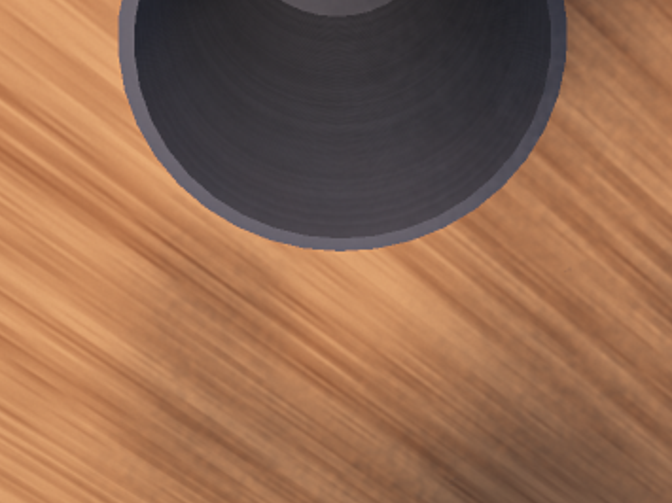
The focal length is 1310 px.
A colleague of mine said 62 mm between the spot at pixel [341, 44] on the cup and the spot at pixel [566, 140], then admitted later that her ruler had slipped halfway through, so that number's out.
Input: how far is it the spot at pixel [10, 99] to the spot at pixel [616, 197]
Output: Estimated: 172 mm.
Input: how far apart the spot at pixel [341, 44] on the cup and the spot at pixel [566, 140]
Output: They're about 75 mm apart.
